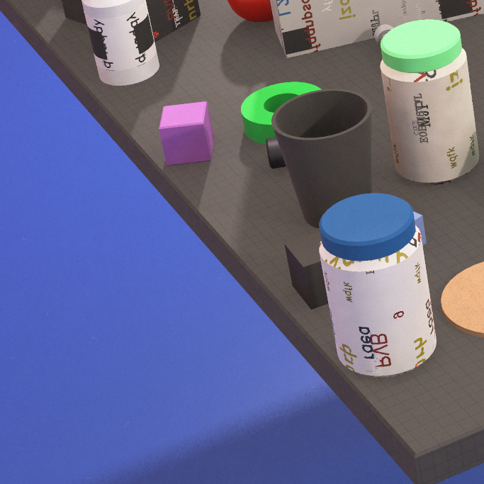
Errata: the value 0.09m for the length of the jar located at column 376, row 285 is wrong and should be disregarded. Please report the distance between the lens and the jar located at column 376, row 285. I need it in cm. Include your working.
Real size ≈ 12.2 cm
Edges: (362, 194), (390, 376)
Size in pixels = sqrt((390 - 362)^2 + (376 - 194)^2) = 184 px
Focal length ≈ 2080 px
Distance = focal length * real size / size in pixels = 2080 * 12.2 / 184 = 137.9 cm
